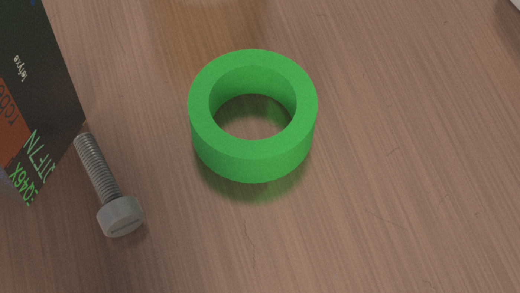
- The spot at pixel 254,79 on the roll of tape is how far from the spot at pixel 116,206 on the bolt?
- 2.9 inches
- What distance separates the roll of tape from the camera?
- 10.8 inches
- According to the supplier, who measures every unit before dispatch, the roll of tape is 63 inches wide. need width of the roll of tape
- Roughly 1.8 inches. The 63 inches figure must have the wrong number or unit.
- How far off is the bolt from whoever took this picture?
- 9.6 inches
